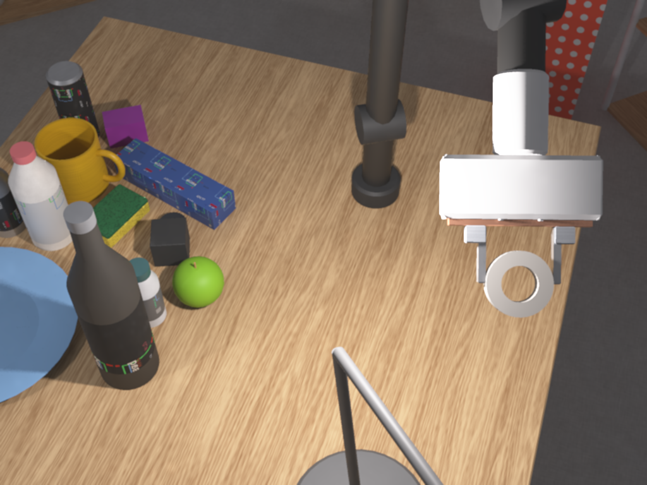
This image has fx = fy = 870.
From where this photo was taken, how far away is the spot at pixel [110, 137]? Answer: 134.3 centimetres
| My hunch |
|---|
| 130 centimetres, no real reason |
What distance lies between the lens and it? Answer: 134.3 centimetres
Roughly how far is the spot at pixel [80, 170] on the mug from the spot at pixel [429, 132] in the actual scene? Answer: 53.8 centimetres
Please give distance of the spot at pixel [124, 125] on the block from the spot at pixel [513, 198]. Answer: 75.7 centimetres
